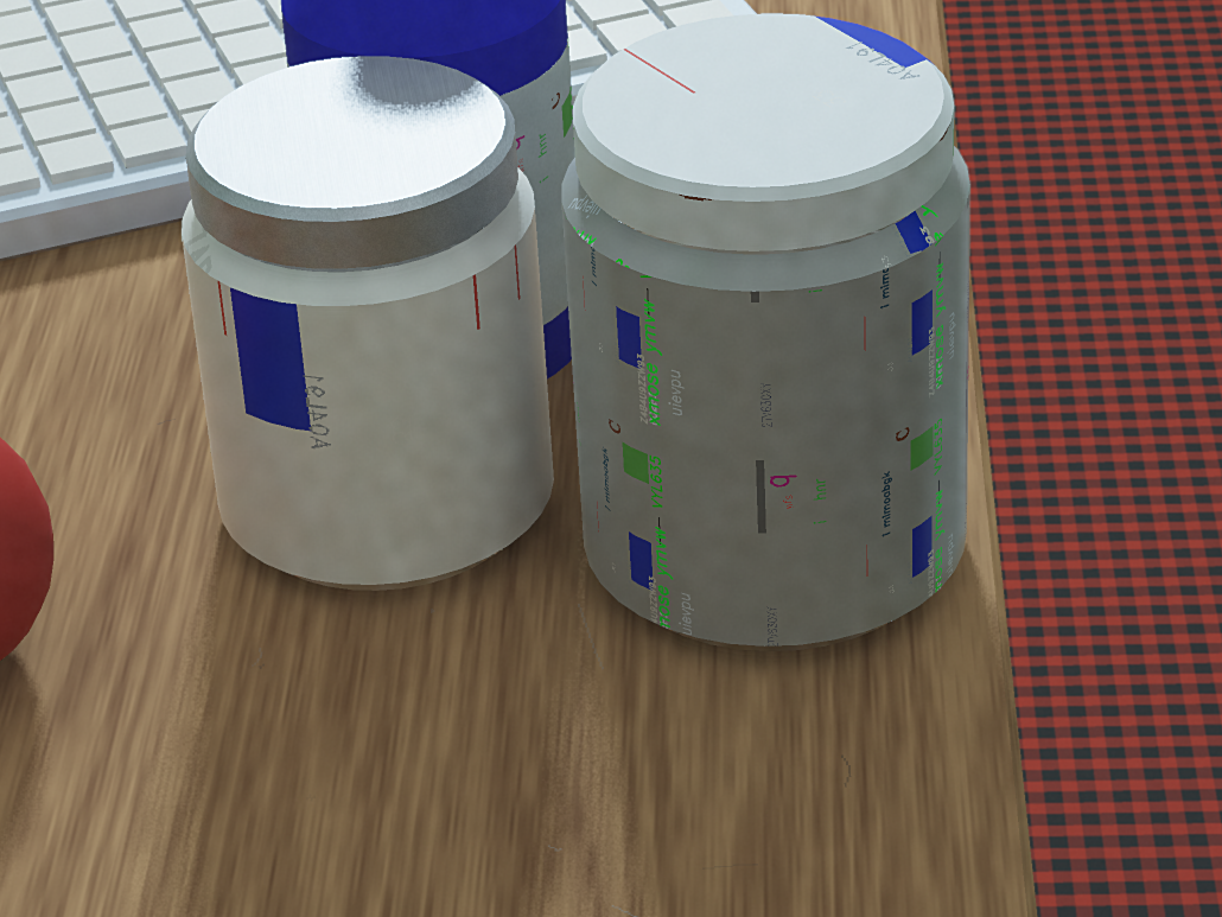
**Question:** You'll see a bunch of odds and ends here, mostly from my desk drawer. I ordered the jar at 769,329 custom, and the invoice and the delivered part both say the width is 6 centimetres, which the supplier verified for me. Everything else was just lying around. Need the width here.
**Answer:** 6 centimetres

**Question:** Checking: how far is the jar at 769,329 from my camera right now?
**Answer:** 50 centimetres

